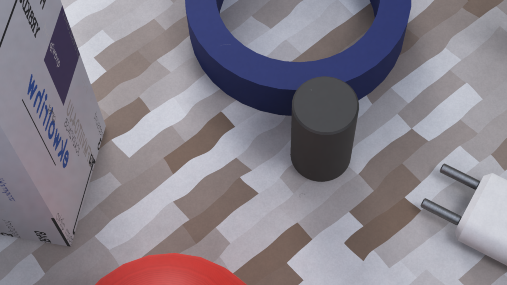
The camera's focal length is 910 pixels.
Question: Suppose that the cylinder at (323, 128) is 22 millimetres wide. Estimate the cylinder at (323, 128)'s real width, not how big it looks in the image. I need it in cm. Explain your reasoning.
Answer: Actual size ≈ 2.2 cm (as stated)
Answer: 2.2 cm
